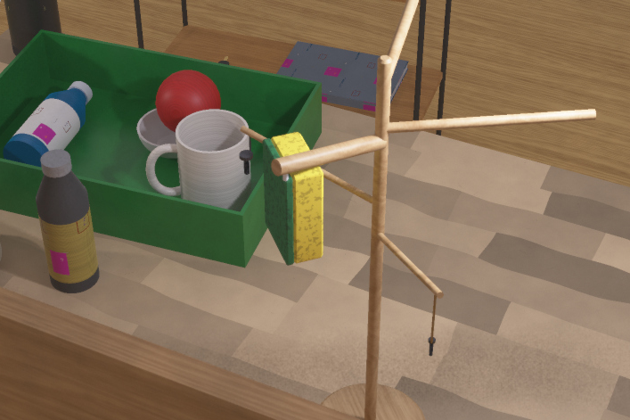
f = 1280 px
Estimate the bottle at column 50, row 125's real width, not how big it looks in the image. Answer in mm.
54mm

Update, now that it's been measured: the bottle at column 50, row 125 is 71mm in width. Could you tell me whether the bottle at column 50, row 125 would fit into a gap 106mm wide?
Yes

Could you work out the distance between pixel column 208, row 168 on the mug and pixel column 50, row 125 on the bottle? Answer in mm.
311mm

